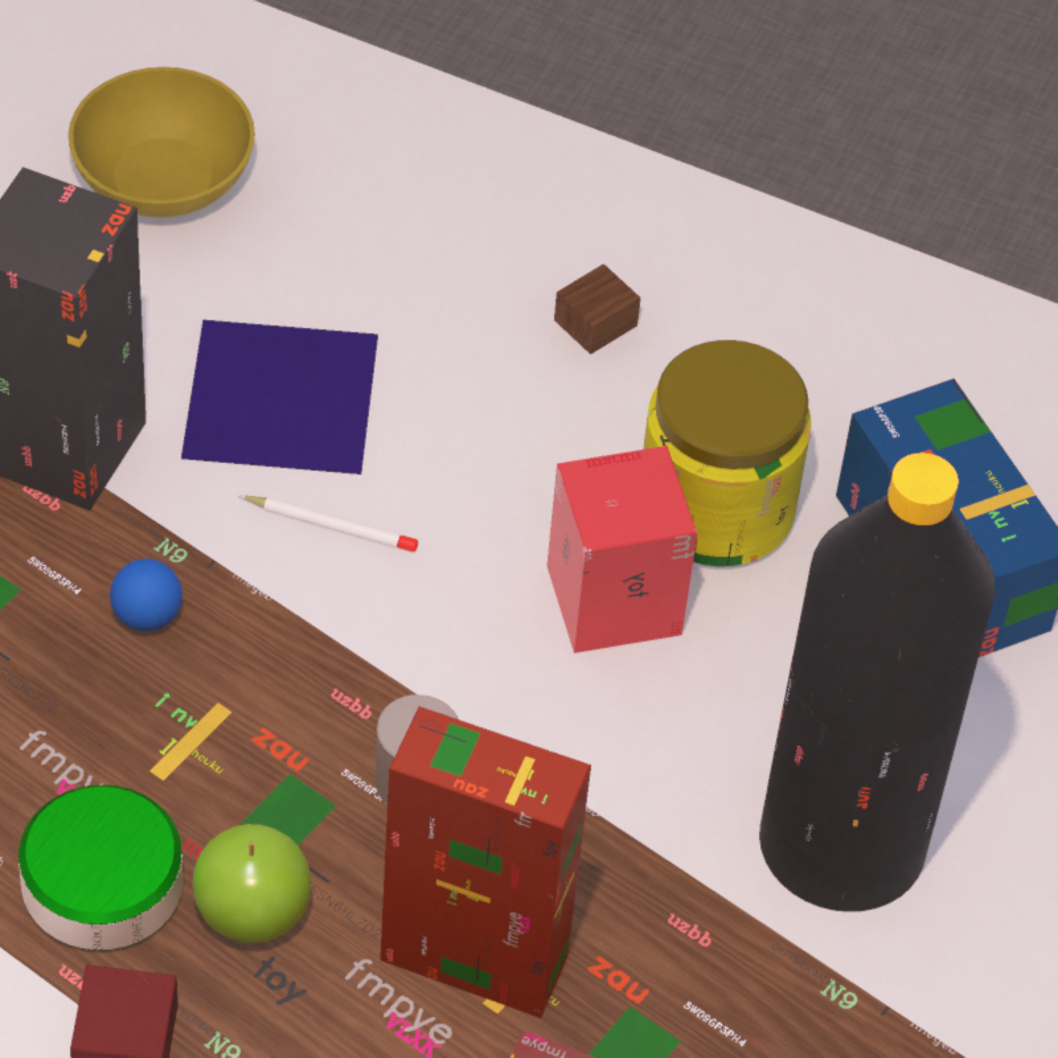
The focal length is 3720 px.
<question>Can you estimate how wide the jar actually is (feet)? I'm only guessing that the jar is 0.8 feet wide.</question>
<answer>0.3 feet.</answer>
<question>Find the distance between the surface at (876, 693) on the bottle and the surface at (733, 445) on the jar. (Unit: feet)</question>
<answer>0.8 feet.</answer>
